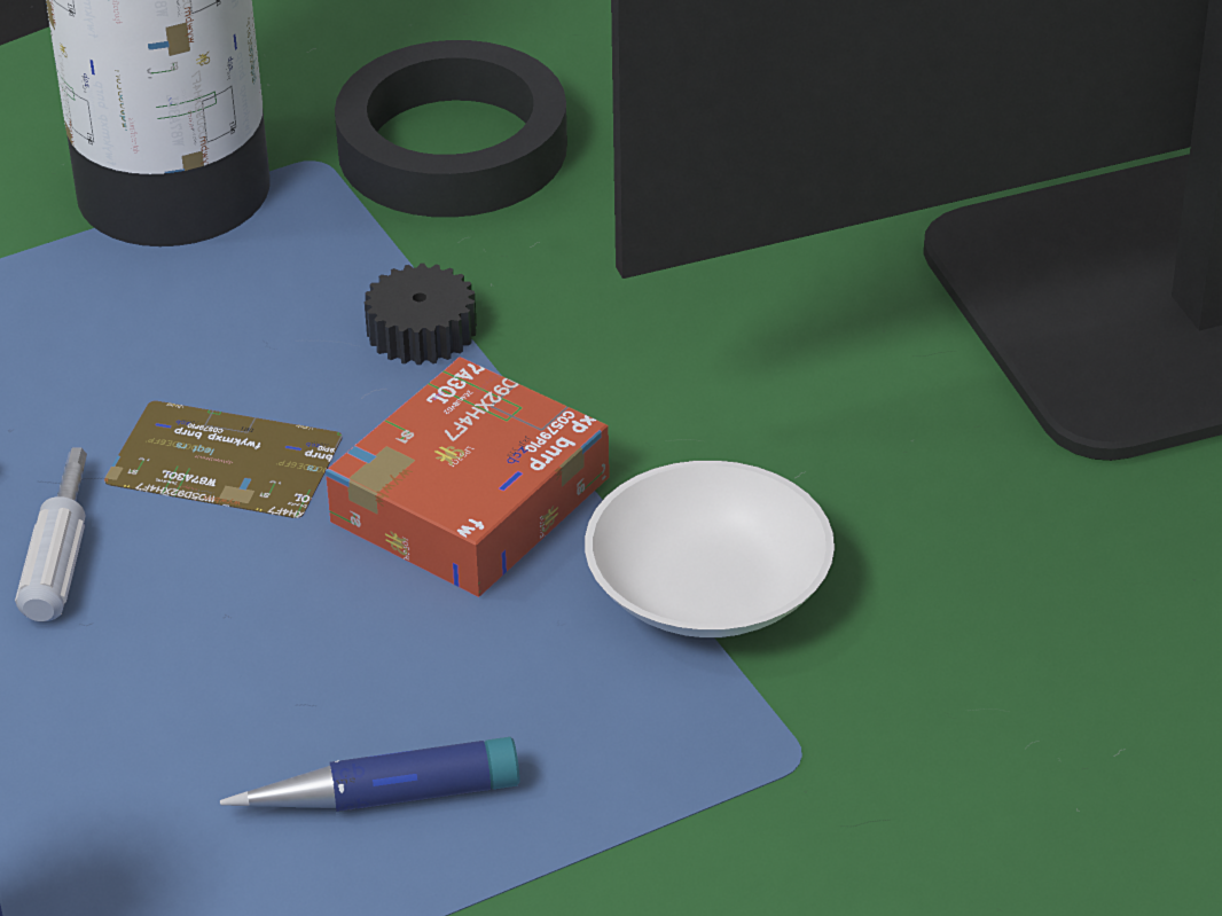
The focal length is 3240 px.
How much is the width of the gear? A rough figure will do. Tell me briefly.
Roughly 5cm.
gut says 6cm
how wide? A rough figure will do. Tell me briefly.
Looks like 5cm.
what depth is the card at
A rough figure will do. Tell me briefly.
Close to 132cm.
